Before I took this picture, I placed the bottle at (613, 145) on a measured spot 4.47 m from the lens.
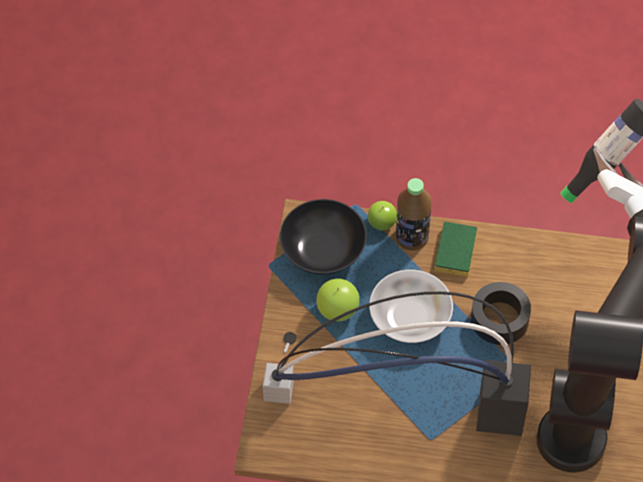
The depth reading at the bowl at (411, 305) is 4.76 m.
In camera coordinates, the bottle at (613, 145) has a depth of 4.47 m.
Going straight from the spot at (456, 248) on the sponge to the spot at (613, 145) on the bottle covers 0.57 m.
